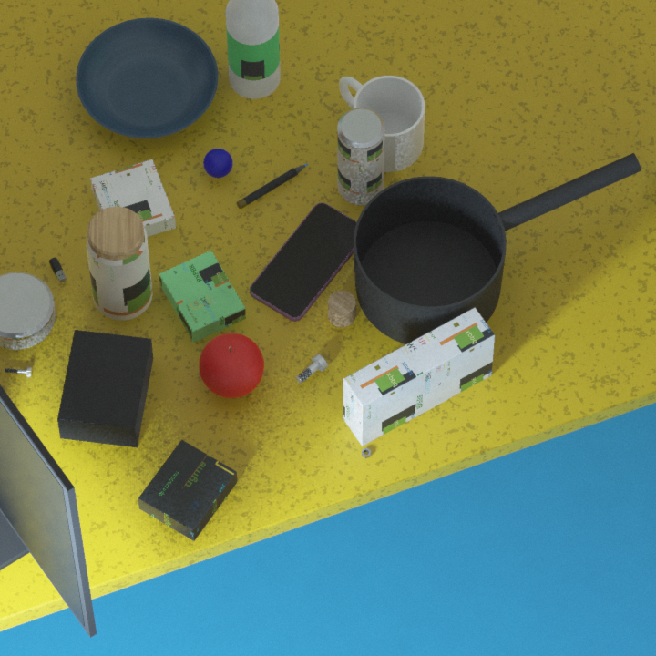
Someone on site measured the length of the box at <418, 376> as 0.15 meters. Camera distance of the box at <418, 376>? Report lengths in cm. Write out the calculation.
Actual span = 15.0 cm (your figure)
Endpoints: (343, 417), (494, 335)
Apparent span = sqrt((494 - 343)^2 + (417 - 335)^2) = 172 px
Focal length ≈ 3590 px
Distance = focal length * actual span / apparent span = 3590 * 15.0 / 172 = 313.1 cm
